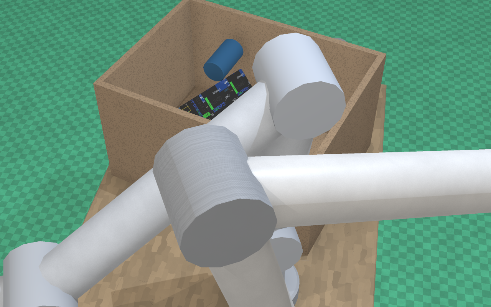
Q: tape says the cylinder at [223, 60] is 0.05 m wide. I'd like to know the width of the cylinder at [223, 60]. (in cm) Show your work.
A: Physical size ≈ 5.0 cm, as given
No estimate is needed, so the answer is 5.0 cm.
